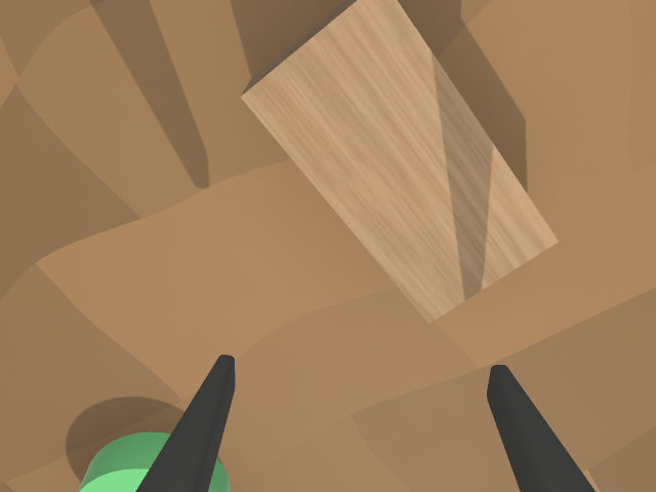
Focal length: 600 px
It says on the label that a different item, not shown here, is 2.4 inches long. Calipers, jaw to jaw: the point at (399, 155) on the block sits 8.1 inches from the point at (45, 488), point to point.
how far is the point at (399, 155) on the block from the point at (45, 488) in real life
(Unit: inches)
8.1 inches.
